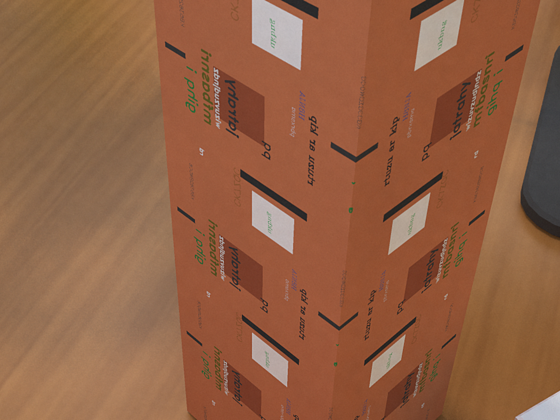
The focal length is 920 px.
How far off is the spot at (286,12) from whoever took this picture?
8in

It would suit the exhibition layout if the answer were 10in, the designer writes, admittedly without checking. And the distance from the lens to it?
8in

